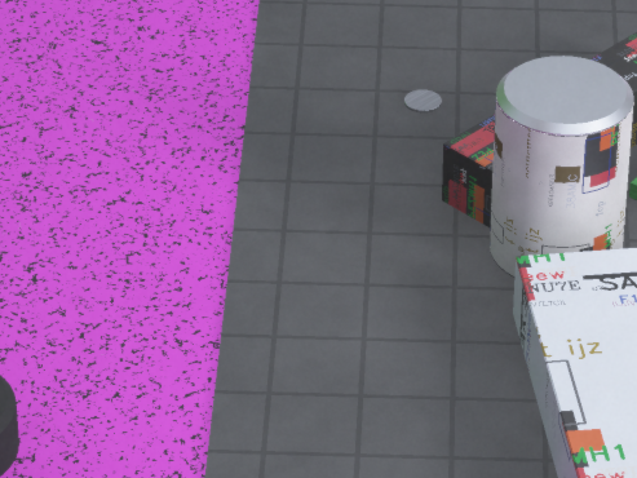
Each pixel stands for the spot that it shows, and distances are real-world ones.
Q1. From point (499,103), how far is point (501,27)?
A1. Looks like 0.27 metres.

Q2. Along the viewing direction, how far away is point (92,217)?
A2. 1.75 metres.

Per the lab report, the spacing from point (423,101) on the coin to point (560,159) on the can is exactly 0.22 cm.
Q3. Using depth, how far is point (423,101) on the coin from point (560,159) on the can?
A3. Roughly 0.22 metres. The 0.22 cm figure must have the wrong number or unit.

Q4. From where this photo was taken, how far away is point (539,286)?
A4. Somewhere near 1.63 metres.

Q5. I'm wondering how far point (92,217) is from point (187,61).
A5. About 0.17 metres apart.

